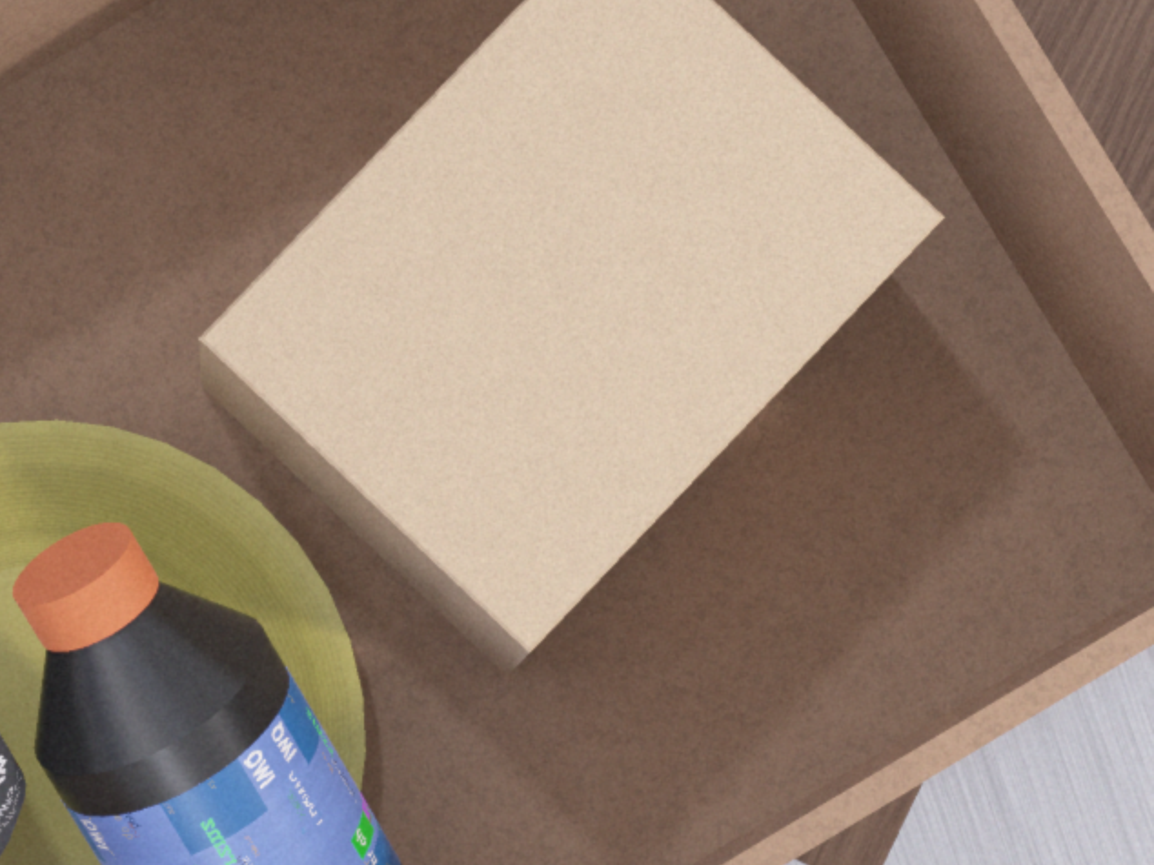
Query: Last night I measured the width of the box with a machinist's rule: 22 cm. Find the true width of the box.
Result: 22 cm
